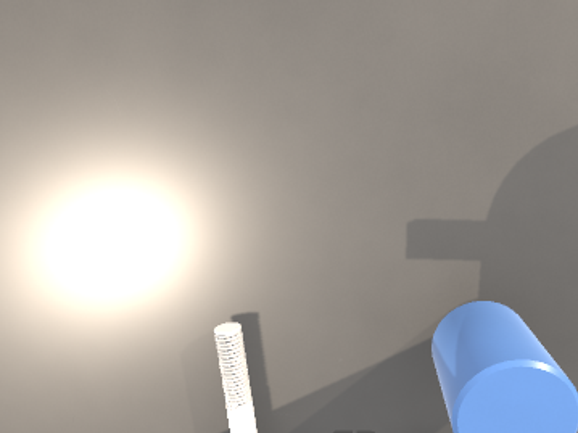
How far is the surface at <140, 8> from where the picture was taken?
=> 16.6 cm.
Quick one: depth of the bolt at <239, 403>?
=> 17.4 cm.
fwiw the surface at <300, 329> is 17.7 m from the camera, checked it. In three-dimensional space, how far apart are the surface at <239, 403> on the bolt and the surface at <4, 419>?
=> 10.2 cm.
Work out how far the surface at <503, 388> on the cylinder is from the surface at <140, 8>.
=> 15.9 cm.
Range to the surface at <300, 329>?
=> I think there's been a mix-up: it looks like 17.7 cm, not 17.7 m.
